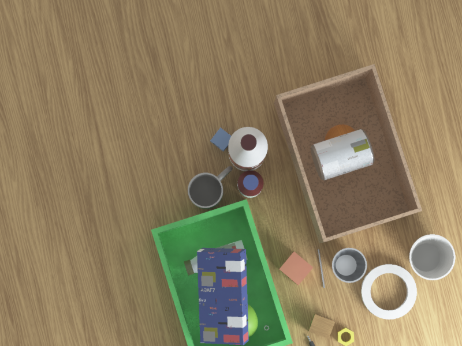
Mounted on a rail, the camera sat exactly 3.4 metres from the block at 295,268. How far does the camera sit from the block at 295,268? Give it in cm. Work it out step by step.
Distance from the camera ≈ 340.0 cm (given)
So the depth is 340.0 cm.
